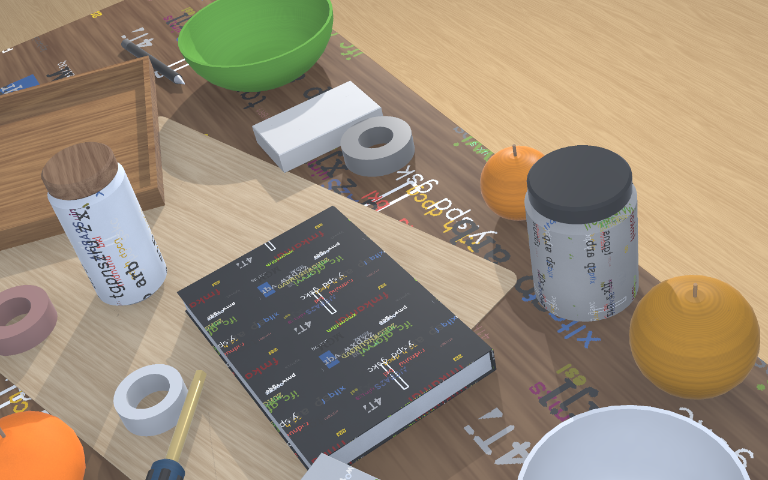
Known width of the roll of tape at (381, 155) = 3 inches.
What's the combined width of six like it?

18 inches

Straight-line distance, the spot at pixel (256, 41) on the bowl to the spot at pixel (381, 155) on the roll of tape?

approx. 13.6 inches

